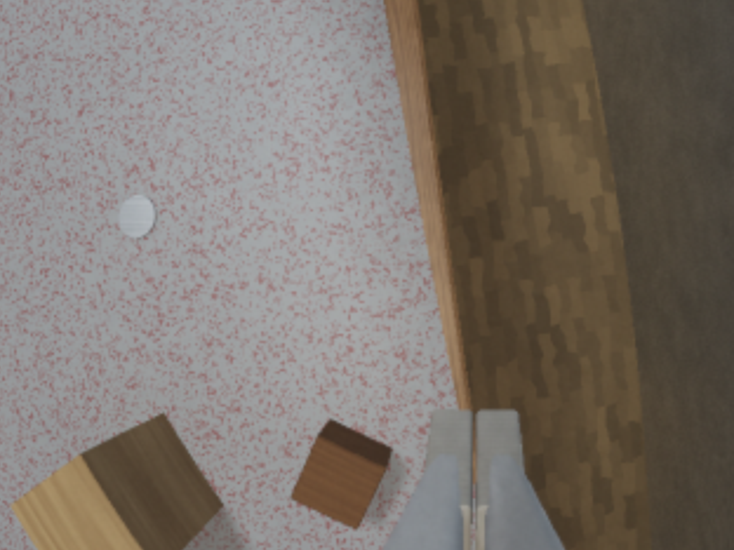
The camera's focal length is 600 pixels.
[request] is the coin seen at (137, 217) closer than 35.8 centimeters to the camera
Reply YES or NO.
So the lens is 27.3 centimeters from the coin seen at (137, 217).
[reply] YES
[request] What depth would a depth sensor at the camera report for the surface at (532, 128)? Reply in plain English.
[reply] It's 110.2 centimeters away.
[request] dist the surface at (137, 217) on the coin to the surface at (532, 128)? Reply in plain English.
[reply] It comes to 96.6 centimeters.
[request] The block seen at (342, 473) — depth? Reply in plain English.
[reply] That's 23.1 centimeters.
